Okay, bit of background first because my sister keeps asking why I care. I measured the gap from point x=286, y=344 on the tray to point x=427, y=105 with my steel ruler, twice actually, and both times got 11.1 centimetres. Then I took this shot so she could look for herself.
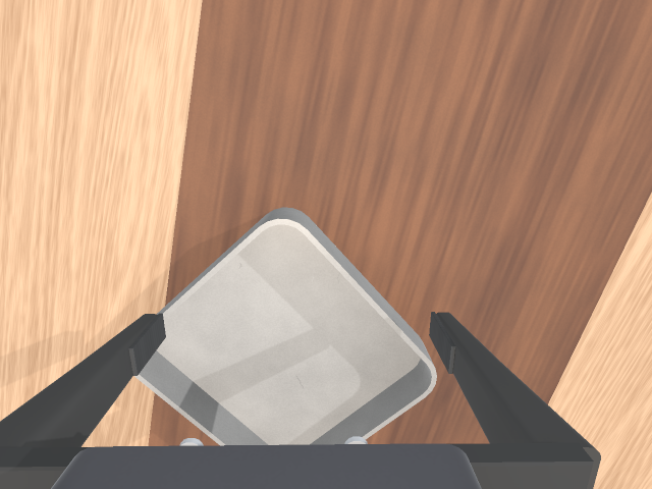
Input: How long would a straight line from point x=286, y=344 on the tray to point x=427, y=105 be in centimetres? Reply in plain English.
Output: Between point x=286, y=344 on the tray and point x=427, y=105, the distance is 11.1 centimetres.
